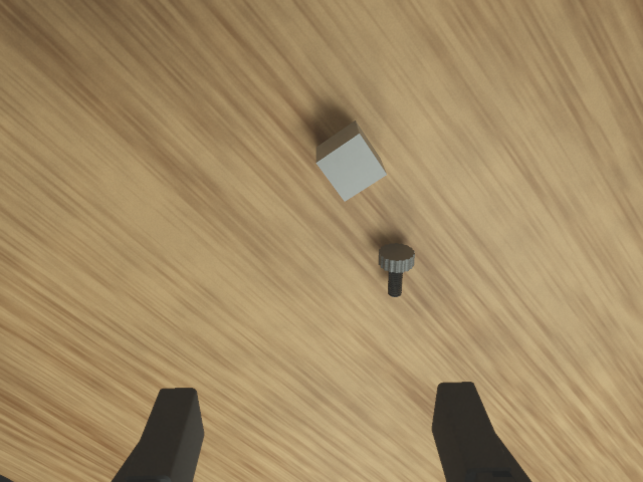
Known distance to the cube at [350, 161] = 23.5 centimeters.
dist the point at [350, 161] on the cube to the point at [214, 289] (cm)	13.4
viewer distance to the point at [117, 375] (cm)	34.1
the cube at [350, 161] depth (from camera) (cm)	23.5
